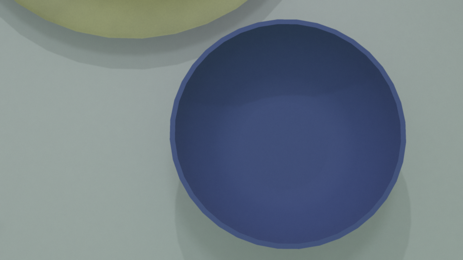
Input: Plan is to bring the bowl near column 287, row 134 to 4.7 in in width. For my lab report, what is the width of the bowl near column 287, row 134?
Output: 5.4 in.
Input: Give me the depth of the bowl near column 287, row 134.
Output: 22.9 in.
